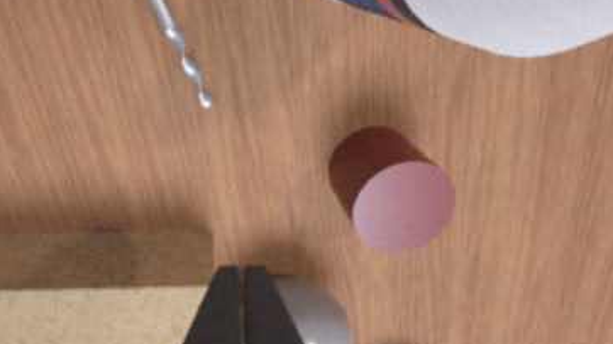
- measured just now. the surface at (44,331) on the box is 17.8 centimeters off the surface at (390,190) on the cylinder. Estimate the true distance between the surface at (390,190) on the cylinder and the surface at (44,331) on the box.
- 17.8 centimeters
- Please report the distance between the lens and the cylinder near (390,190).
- Around 21.5 centimeters
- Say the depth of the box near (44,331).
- Around 20.5 centimeters
